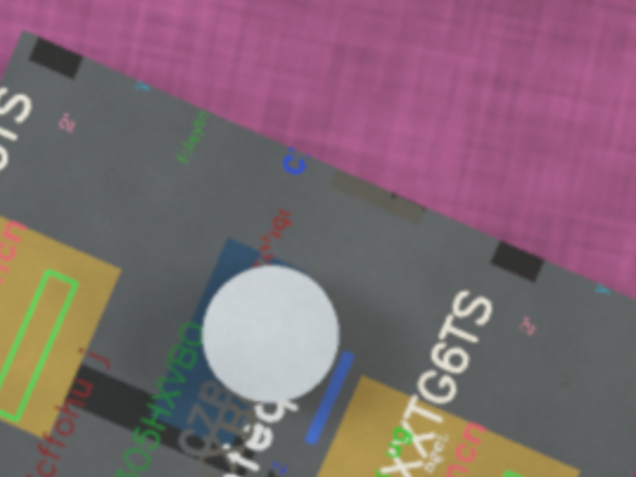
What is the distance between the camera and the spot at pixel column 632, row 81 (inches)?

The spot at pixel column 632, row 81 sits 13.3 inches from the camera.

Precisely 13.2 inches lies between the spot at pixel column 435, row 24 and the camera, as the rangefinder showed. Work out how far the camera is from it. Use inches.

The camera sees the spot at pixel column 435, row 24 at a depth of 13.2 inches.

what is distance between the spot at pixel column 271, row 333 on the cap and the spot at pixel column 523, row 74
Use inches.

As the crow flies, the spot at pixel column 271, row 333 on the cap to the spot at pixel column 523, row 74 is 4.8 inches.

